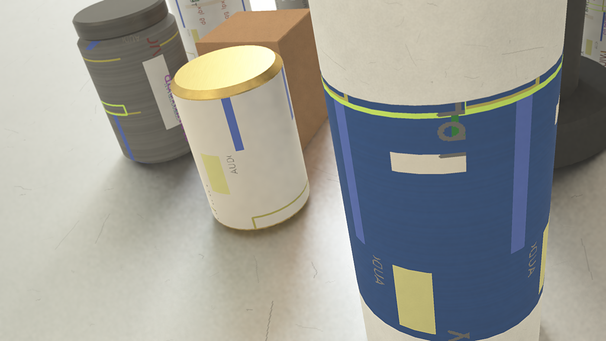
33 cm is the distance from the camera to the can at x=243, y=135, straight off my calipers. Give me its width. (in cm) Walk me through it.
Depth ≈ 33.0 cm (from the question)
Opposite edges: (193, 155), (295, 121)
Size in the image = √((295 - 193)² + (155 - 121)²) = 108 px
Focal length ≈ 560 px
Physical size = depth · size in the image / focal length = 33.0 · 108 / 560 = 6.4 cm
